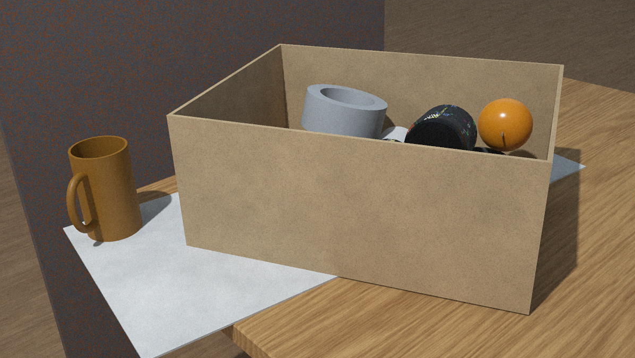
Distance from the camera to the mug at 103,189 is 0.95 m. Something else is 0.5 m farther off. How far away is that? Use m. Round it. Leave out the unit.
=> 1.45
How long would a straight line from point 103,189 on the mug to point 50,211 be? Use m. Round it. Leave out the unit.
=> 0.64
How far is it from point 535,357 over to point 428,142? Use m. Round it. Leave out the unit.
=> 0.3
